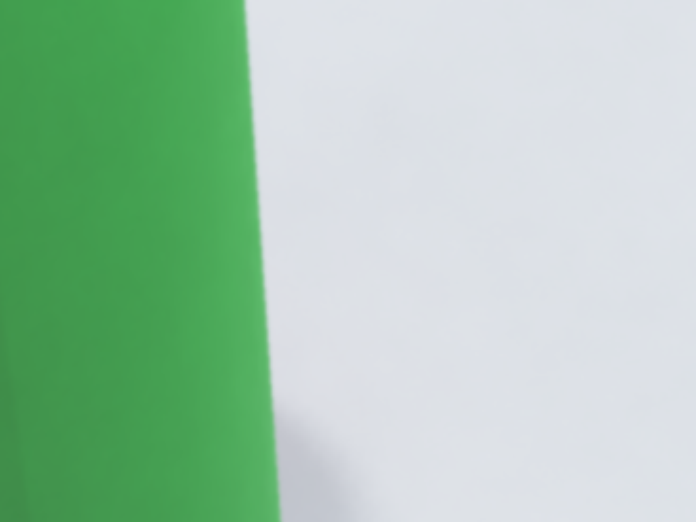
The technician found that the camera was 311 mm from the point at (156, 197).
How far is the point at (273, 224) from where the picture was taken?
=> 647 mm.
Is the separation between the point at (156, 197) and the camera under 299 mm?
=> No.
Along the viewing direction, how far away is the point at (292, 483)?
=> 609 mm.
